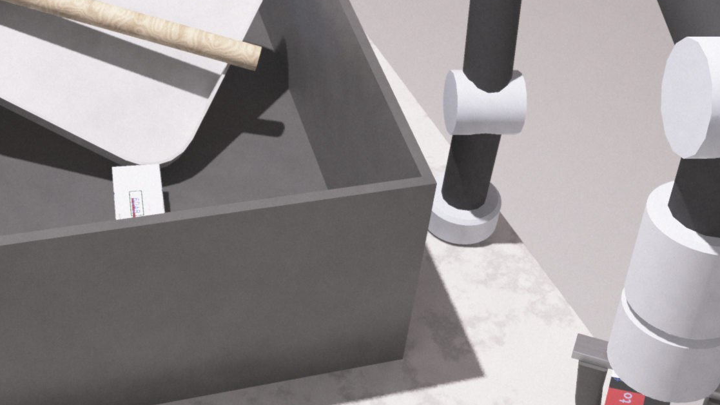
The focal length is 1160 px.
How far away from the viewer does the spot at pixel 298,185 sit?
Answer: around 118.6 cm
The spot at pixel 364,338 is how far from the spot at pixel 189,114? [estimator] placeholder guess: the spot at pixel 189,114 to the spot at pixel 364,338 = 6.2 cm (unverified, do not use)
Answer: around 33.3 cm
